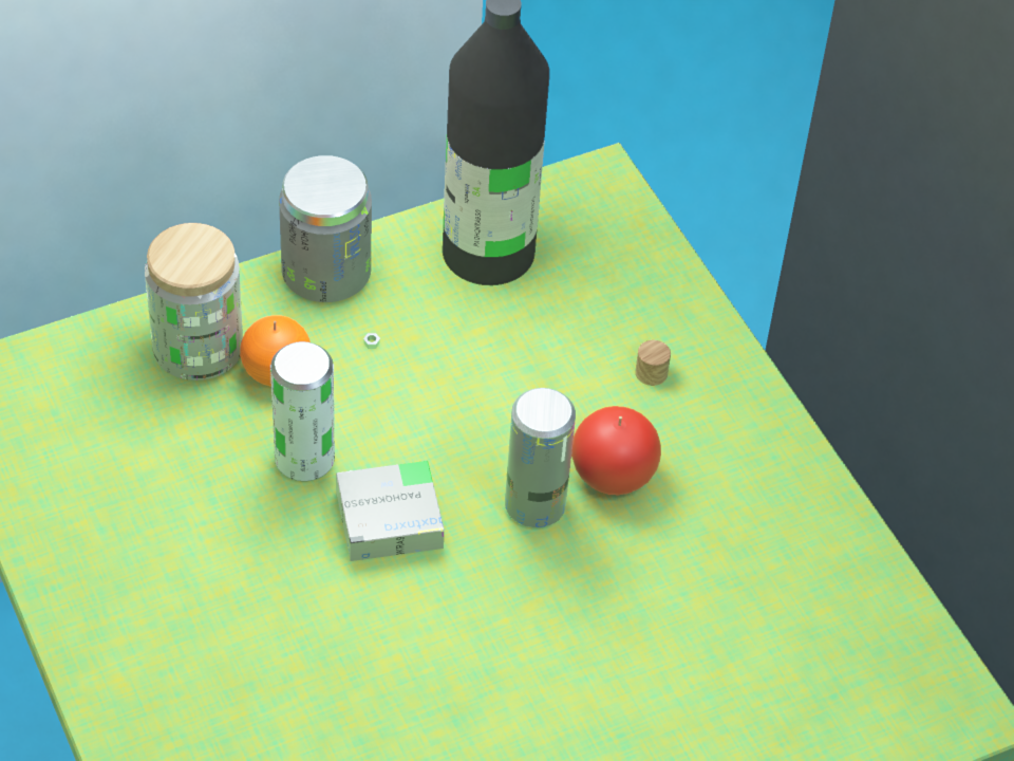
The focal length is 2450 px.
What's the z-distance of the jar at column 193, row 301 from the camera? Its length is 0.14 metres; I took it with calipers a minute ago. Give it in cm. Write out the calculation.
Physical size = 14.0 cm, as given
Endpoints: (189, 223), (198, 379)
Apparent size = sqrt((198 - 189)**2 + (379 - 223)**2) = 156 px
Depth = focal length * physical size / apparent size = 2450 * 14.0 / 156 = 219.9 cm
